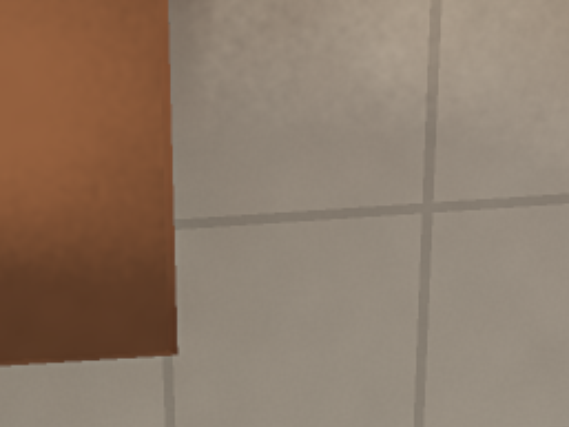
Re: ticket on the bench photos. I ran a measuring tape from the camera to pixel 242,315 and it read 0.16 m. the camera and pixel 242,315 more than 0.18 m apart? No
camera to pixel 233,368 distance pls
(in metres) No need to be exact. It's 0.16 m away.
